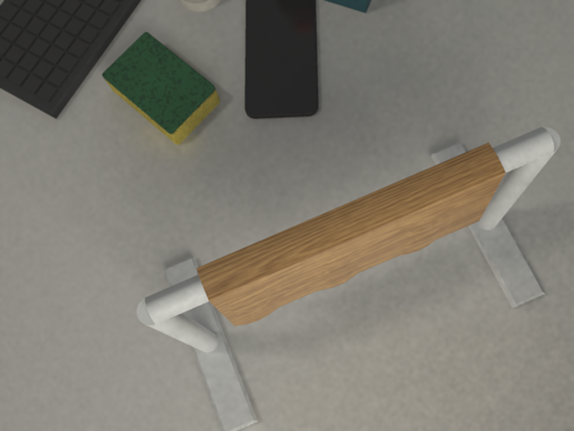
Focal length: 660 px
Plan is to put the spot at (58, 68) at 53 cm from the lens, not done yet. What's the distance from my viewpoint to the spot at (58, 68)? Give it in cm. Looks like 68 cm.
